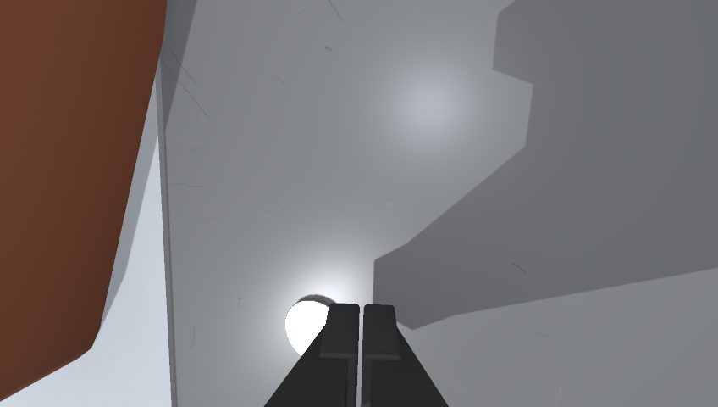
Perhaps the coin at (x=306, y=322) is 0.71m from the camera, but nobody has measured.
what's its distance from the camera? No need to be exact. 0.12m
